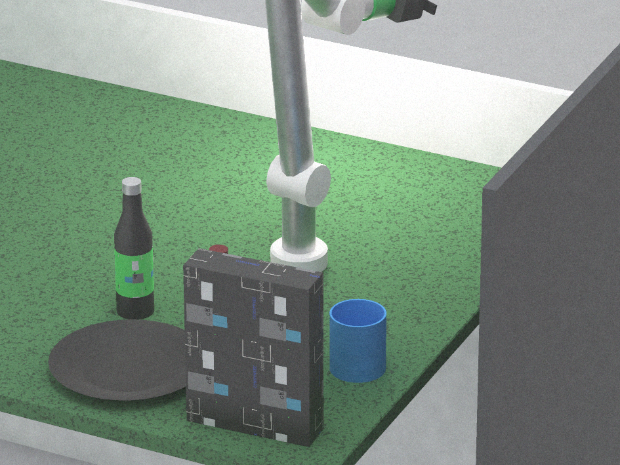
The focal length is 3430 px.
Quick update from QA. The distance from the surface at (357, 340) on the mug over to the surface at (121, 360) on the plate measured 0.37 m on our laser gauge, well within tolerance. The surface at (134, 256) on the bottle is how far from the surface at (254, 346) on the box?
Straight line: 0.39 m.
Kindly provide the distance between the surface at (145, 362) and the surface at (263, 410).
0.28 m
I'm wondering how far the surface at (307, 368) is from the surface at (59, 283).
It comes to 0.64 m.
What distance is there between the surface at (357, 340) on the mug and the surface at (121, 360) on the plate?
The answer is 0.37 m.
